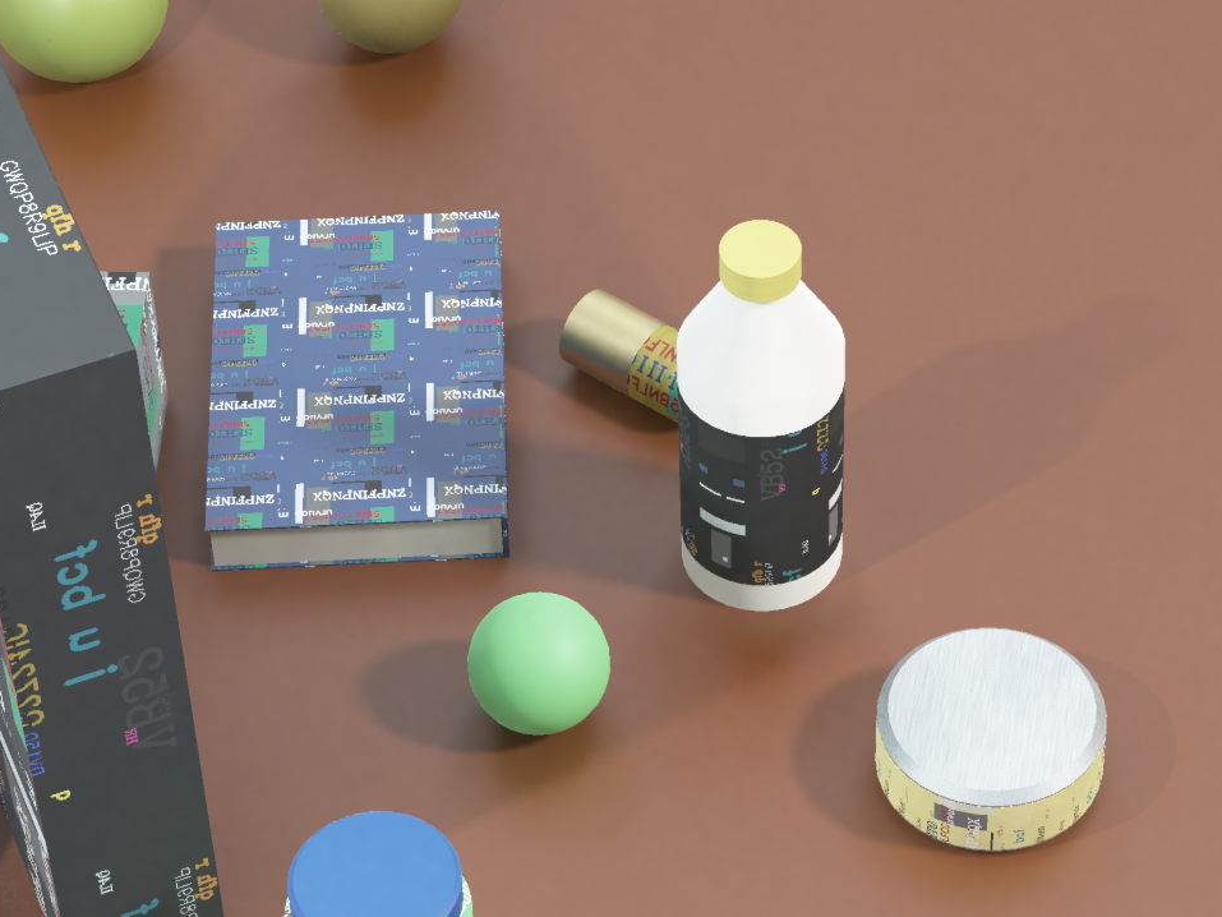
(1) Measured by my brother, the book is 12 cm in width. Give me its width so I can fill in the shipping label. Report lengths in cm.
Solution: 12 cm
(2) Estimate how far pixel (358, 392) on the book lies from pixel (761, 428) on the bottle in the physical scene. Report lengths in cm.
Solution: It comes to 21 cm.
